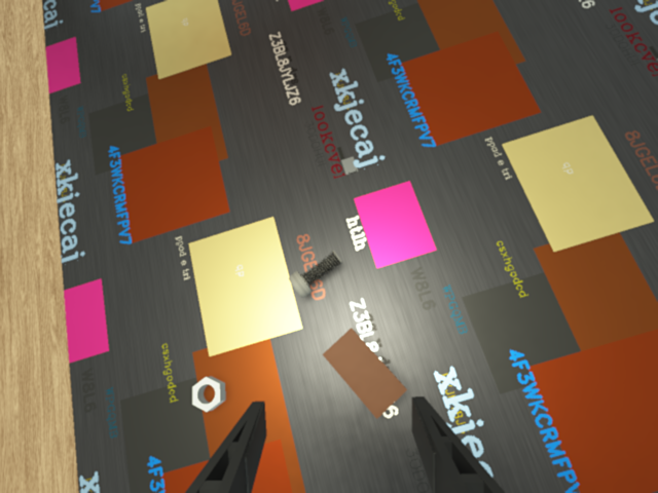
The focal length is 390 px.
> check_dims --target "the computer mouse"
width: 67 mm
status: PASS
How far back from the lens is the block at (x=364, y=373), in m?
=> 0.24 m or so.
